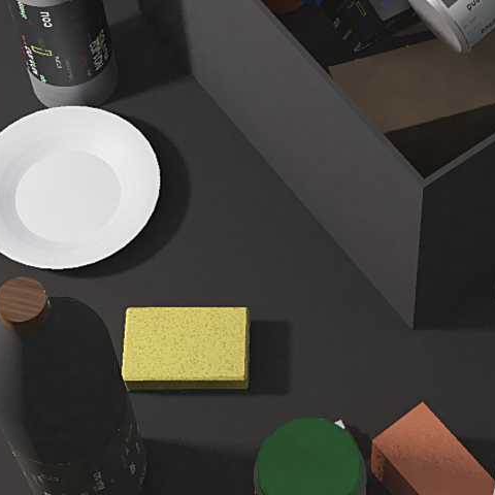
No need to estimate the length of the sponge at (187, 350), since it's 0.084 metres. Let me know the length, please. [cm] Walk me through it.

Physical size = 8.4 cm (your figure)
There's nothing to calculate: the length is 8.4 cm.
